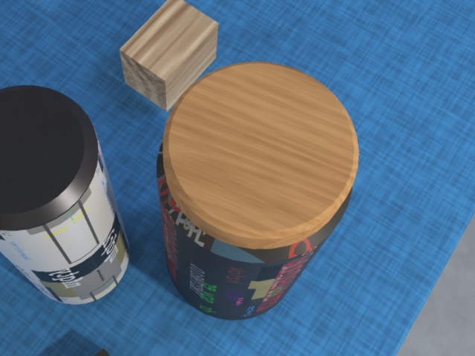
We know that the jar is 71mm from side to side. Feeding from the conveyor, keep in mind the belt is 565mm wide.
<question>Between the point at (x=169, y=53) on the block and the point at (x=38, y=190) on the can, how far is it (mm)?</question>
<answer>I get 173mm.</answer>
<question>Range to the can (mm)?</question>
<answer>218mm from the camera.</answer>
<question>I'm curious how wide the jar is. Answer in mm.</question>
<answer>71mm</answer>
